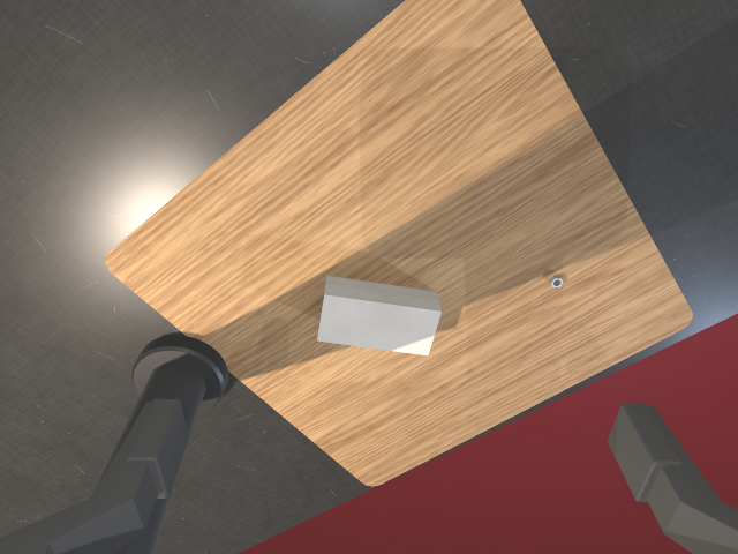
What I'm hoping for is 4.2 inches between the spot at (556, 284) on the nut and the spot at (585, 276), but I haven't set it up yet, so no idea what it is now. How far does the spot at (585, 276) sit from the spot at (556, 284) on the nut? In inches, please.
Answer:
~1.1 inches
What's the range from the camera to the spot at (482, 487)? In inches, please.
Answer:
~76.2 inches
